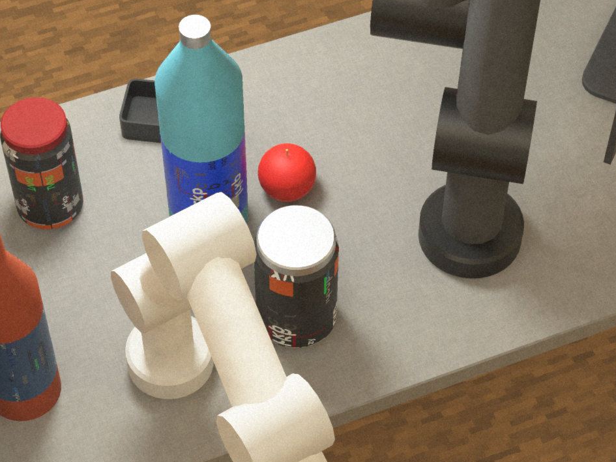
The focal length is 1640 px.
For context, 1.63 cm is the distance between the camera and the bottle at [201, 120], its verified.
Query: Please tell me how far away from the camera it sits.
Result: It looks closer to 1.63 metres, so I'd double-check that 1.63 cm.
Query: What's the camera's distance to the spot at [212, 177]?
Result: ~1.7 metres
